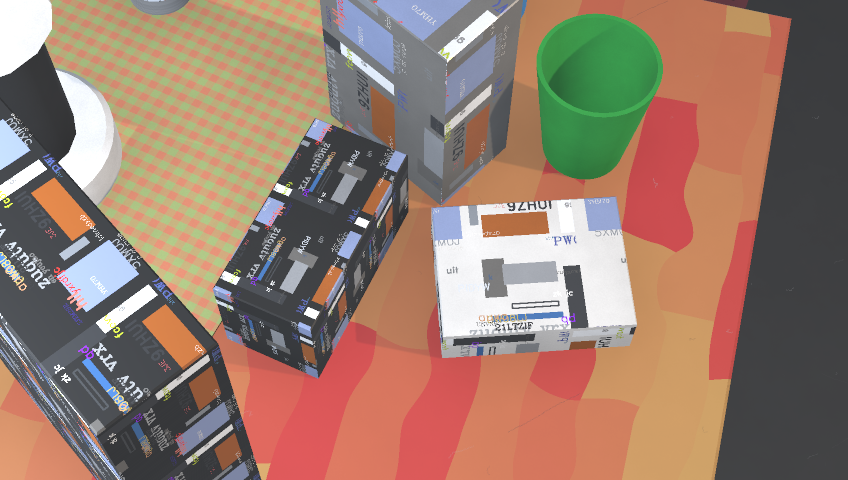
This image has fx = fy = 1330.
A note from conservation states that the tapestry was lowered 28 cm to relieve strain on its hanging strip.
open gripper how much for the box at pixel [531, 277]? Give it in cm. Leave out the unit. 11.5
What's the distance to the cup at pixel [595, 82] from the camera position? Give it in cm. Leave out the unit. 86.2
